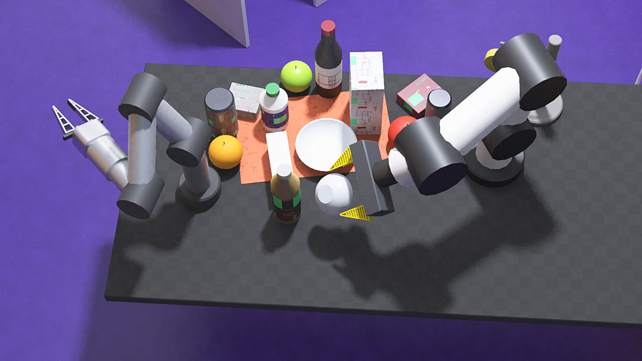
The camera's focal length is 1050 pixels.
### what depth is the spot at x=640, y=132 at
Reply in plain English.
I'd estimate 2.36 meters.

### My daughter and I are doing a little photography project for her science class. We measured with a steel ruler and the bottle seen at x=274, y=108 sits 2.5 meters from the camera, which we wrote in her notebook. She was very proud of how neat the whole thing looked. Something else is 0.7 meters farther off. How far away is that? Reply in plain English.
It works out to 3.2 meters.

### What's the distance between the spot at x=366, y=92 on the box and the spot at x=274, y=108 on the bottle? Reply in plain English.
Straight line: 0.23 meters.

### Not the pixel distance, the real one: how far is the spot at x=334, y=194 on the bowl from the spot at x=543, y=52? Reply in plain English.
0.54 meters

